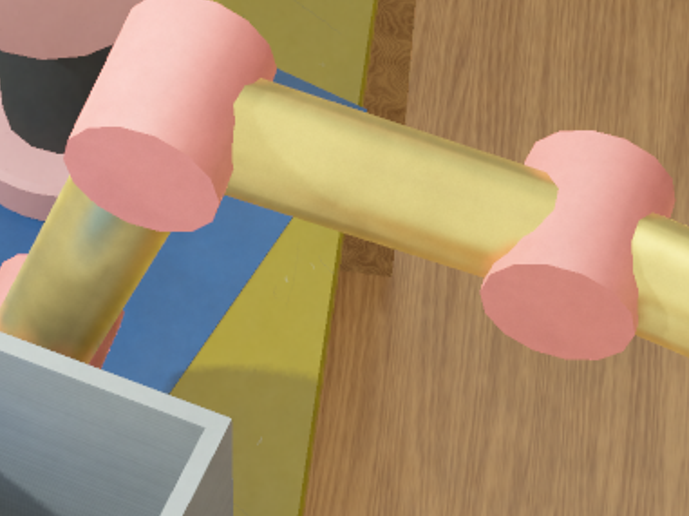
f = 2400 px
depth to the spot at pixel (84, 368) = 1115 mm
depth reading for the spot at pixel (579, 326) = 1042 mm
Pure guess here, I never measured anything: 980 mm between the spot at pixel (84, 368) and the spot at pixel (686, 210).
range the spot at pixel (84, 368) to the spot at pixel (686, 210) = 1527 mm
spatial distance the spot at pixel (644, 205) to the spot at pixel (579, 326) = 60 mm
